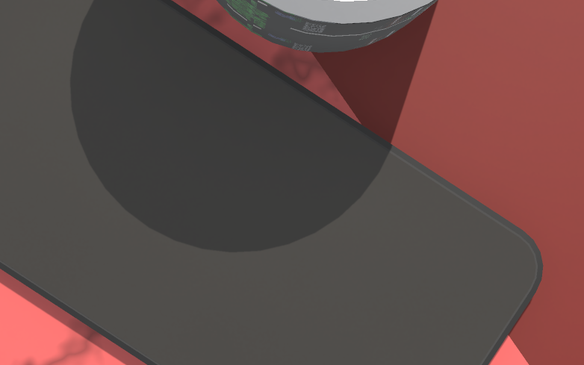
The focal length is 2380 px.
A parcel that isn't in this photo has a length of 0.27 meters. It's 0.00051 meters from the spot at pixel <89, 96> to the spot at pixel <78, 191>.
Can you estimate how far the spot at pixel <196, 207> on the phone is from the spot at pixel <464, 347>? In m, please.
0.073 meters
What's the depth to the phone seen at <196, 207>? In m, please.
0.572 meters
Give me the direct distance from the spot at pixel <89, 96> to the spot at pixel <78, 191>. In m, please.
About 0.023 meters, going by the photo. Is 0.00051 meters a typo?
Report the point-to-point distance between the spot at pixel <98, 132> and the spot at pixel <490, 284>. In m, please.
0.101 meters
